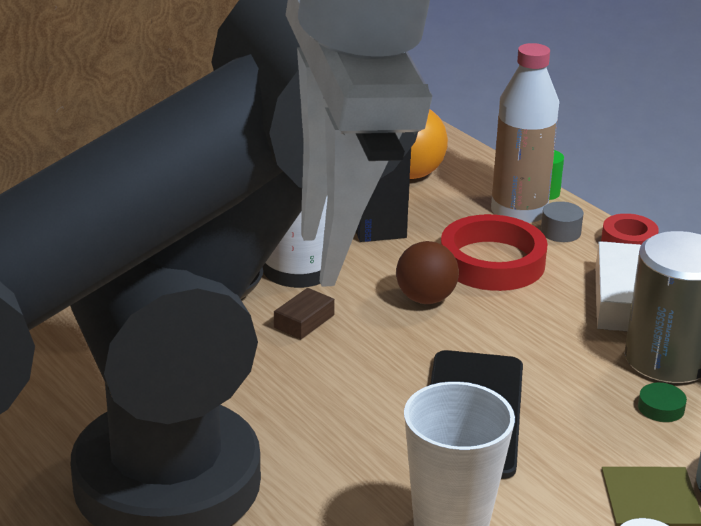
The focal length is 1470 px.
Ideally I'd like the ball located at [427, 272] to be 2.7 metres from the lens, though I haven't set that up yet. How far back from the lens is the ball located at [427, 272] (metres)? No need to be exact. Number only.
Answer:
1.31
